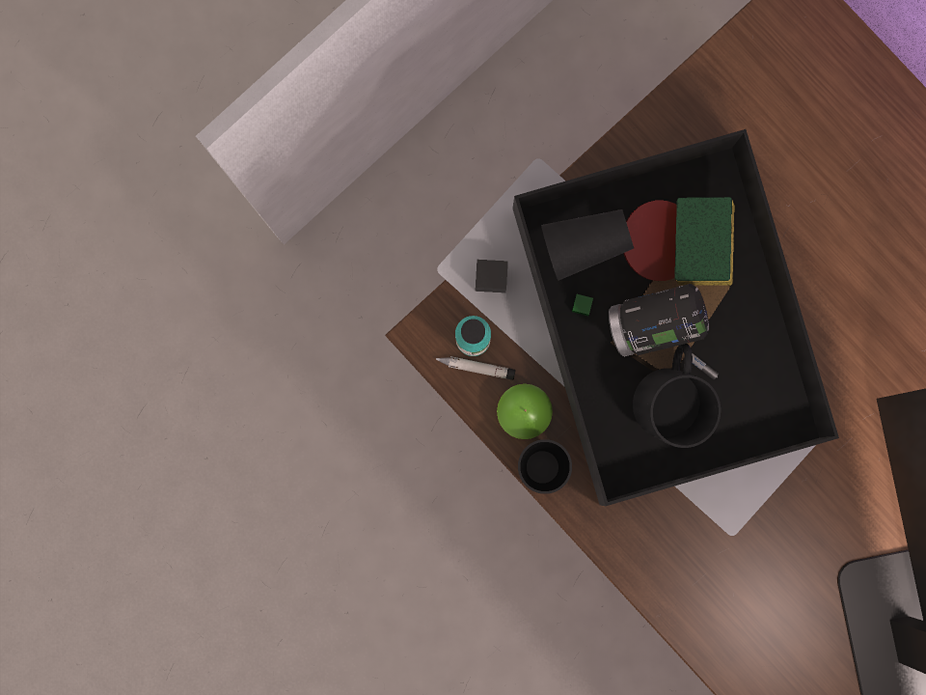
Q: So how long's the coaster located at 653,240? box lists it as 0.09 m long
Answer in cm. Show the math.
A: Real size ≈ 9.0 cm (given)
There's nothing to calculate: the length is 9.0 cm.
